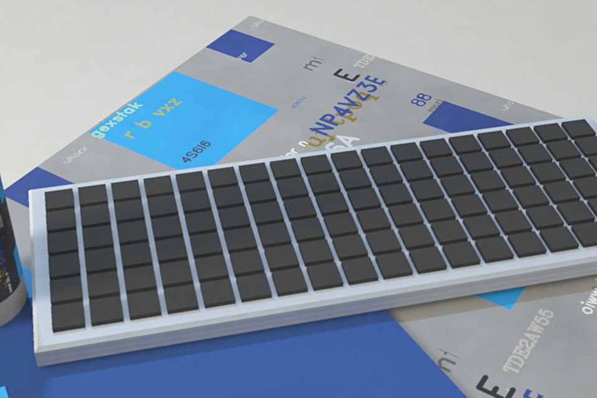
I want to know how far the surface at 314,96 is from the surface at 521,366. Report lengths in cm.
26.5 centimeters
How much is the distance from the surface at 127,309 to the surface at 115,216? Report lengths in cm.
7.1 centimeters
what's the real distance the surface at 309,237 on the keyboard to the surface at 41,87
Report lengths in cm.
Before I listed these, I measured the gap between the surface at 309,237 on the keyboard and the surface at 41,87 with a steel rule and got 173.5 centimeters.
173.5 centimeters
